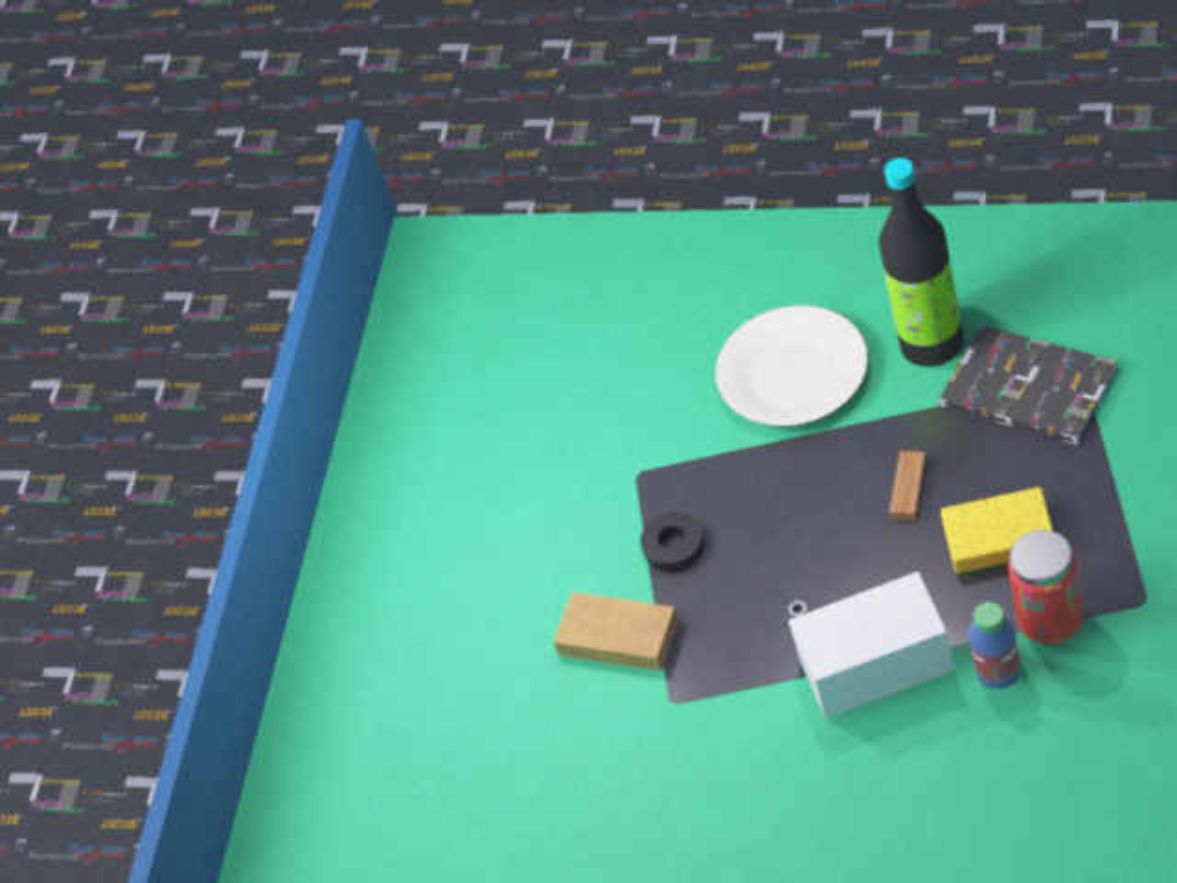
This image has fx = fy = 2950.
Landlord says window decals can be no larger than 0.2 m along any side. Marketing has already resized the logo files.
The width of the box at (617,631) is 0.07 m.
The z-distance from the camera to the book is 3.39 m.
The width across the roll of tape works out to 0.07 m.
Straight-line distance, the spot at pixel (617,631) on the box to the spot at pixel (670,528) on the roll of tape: 0.16 m.
